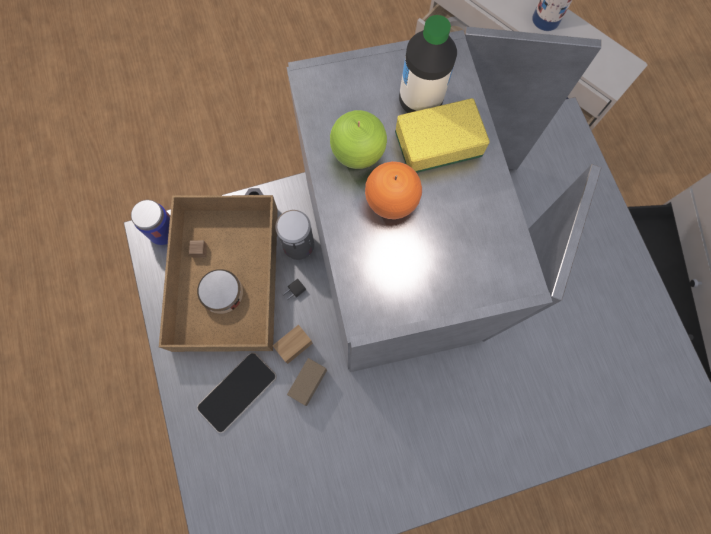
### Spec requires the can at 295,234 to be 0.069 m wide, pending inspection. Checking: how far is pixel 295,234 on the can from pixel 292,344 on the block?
About 0.209 m.

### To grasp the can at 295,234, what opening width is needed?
About 0.062 m.

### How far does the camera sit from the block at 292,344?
About 1.018 m.

